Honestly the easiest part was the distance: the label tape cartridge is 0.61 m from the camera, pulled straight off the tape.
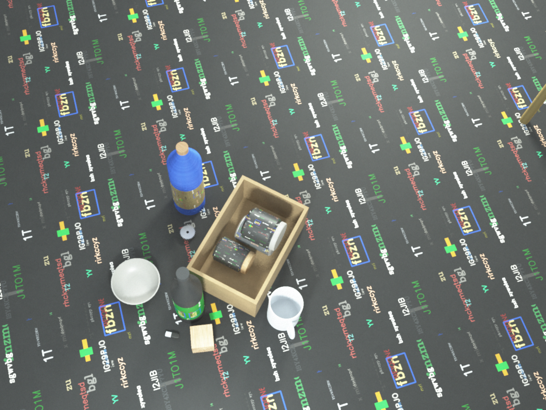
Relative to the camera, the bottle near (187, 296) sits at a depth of 1.54 m.
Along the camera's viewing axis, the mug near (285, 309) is 1.75 m out.
